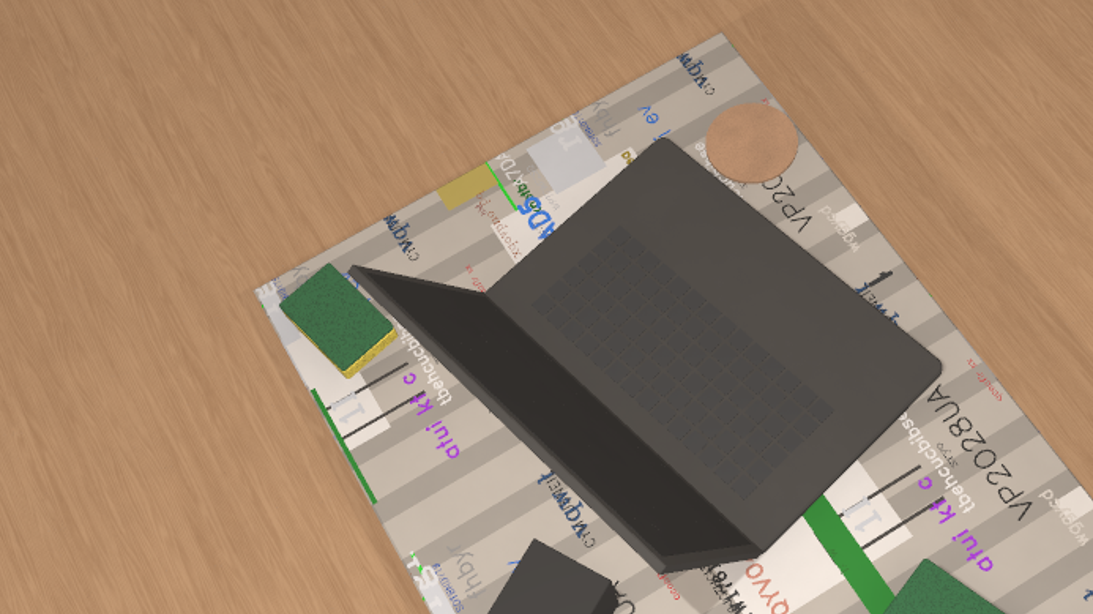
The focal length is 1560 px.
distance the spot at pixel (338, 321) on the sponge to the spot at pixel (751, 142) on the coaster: 0.42 m
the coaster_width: 0.09 m
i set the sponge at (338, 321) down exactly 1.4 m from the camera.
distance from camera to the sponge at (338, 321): 1.4 m
